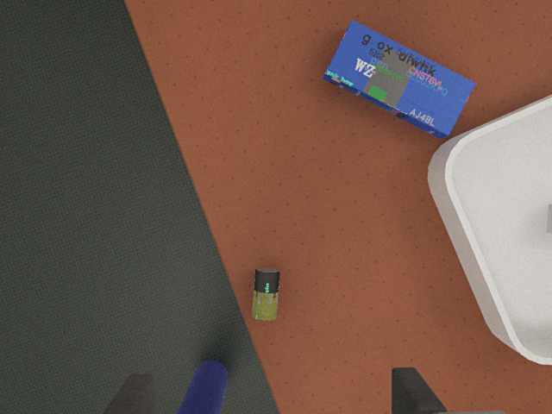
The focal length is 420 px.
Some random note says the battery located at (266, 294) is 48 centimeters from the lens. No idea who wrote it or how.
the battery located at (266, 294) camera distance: 43 centimeters.
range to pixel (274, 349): 46 centimeters.
